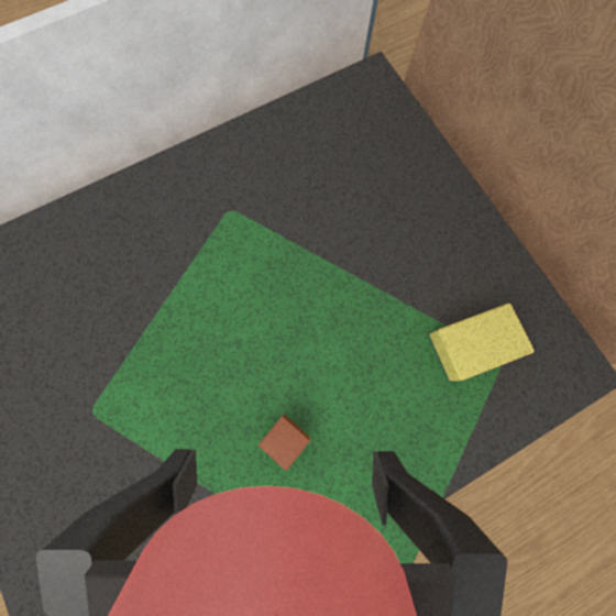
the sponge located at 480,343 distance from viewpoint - 44.8 cm
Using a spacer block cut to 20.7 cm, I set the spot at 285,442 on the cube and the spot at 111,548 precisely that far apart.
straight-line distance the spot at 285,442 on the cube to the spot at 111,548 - 20.7 cm
